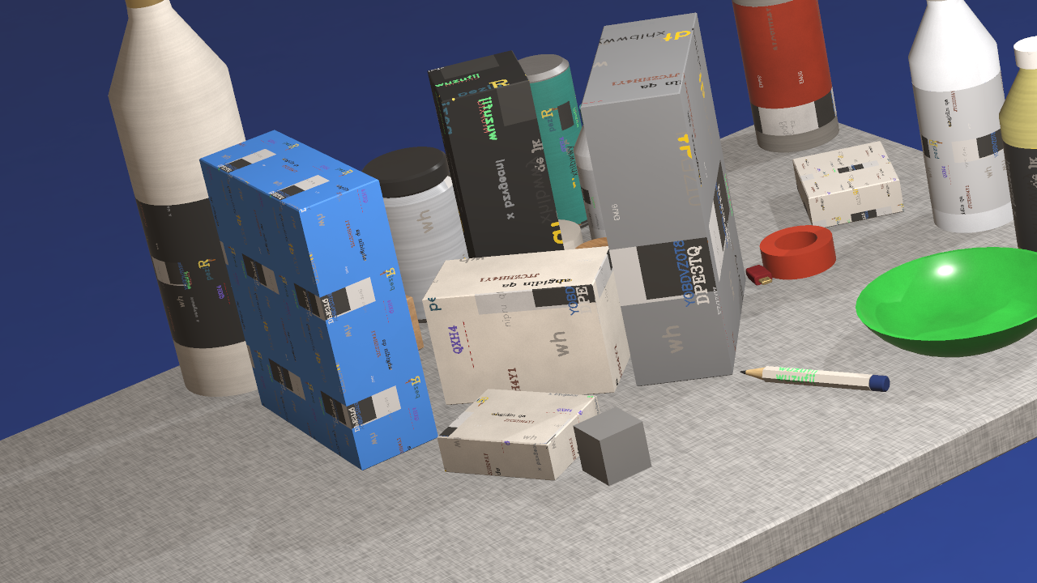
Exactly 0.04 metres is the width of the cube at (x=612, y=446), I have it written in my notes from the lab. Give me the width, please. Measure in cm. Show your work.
Physical size ≈ 4.0 cm (your figure)
So the width is 4.0 cm.
